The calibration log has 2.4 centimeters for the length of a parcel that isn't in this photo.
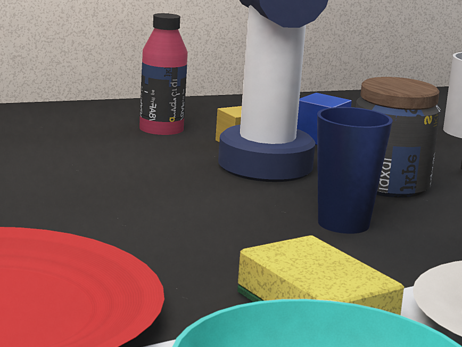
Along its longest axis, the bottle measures 13 centimeters.
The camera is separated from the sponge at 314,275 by 82 centimeters.
